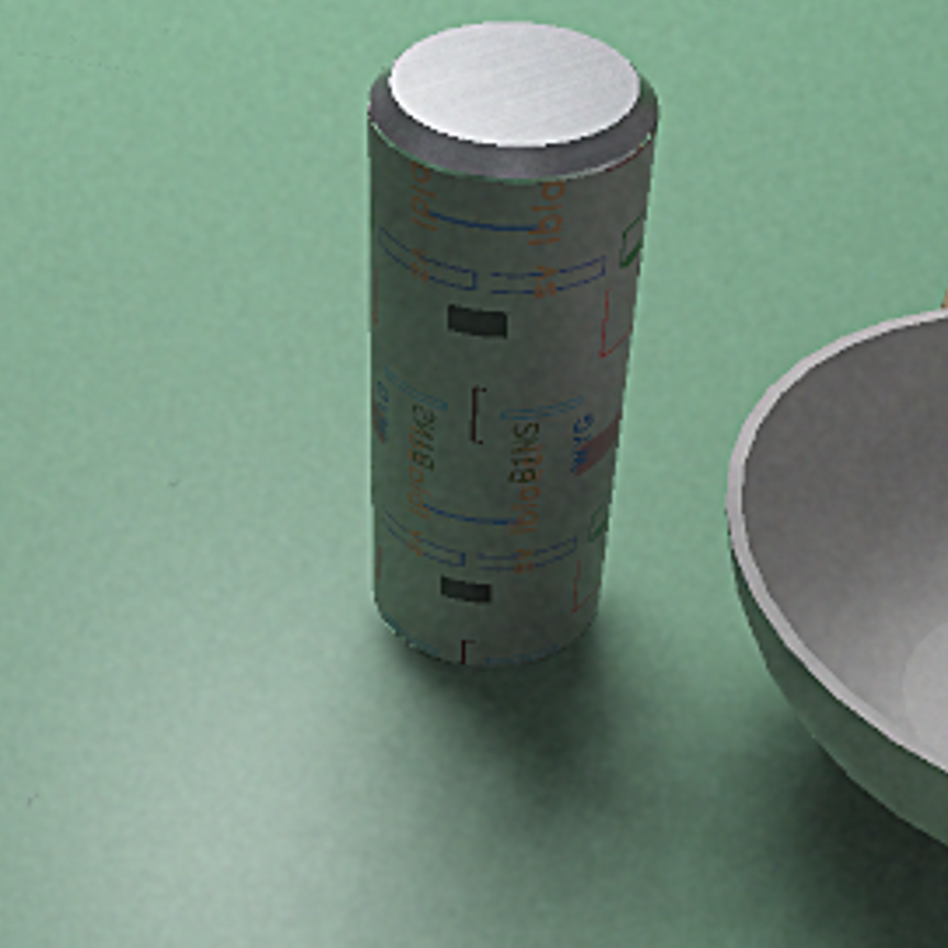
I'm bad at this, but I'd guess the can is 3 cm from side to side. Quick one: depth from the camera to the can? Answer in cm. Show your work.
Physical span ≈ 5.0 cm
Edge pixels: (372, 344), (627, 344)
Apparent span = 627 − 372 = 255 px
Focal length ≈ 1690 px
Depth = focal length × physical span / apparent span = 1690 × 5.0 / 255 = 33.1 cm
